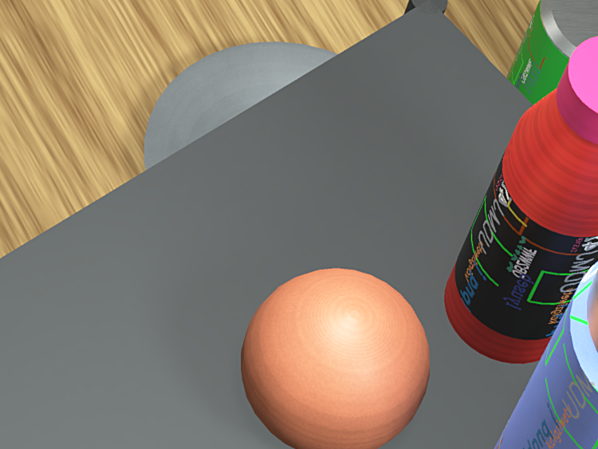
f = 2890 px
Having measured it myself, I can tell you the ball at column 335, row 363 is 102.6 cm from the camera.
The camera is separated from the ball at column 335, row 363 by 102.6 cm.
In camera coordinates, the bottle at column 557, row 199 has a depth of 102.8 cm.
